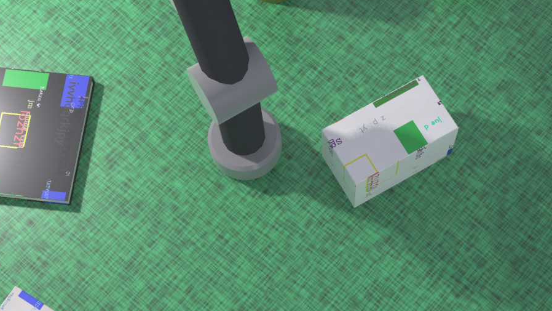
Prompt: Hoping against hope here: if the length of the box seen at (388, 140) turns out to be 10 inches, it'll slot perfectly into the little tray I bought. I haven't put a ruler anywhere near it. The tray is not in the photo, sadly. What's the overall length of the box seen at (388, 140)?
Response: Probably 5.3 inches.

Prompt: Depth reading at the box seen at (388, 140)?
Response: The depth is 41.6 inches.

